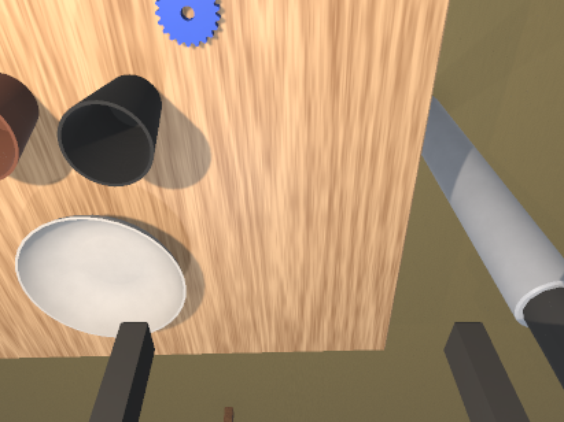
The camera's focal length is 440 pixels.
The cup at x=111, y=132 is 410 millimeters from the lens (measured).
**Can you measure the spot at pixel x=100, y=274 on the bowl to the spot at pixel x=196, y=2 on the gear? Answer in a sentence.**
I get 347 millimeters.

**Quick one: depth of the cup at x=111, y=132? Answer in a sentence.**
The stated value is 410 millimeters.

